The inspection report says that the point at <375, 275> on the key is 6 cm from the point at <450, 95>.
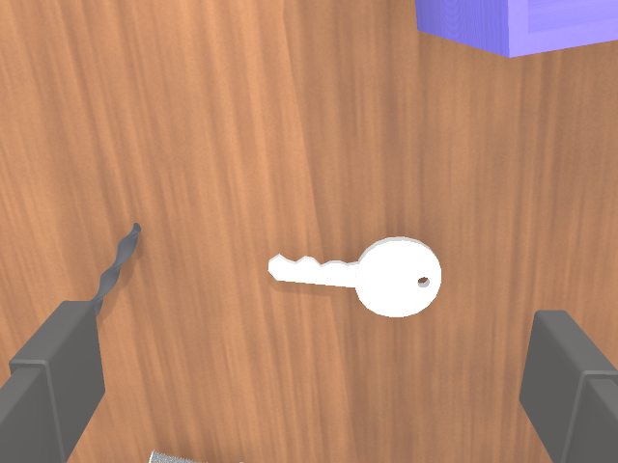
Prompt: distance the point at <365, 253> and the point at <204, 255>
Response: 5.2 cm

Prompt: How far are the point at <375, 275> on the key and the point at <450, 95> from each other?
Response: From what you told me, 6 cm.

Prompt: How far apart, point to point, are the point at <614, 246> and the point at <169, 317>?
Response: 14.8 cm

